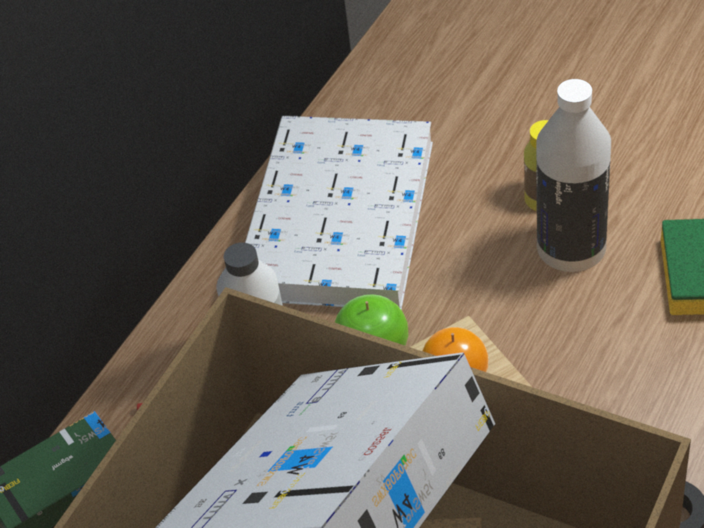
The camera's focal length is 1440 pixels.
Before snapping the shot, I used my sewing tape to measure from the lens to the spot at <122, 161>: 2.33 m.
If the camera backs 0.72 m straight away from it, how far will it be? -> 3.05 m.
